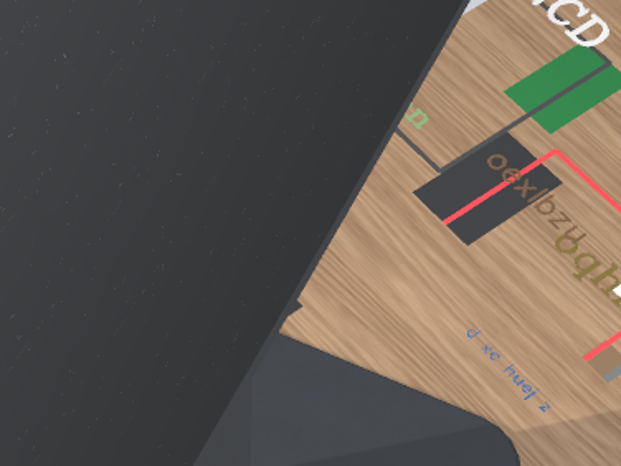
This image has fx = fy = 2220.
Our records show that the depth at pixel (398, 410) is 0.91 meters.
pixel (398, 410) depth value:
0.91 meters
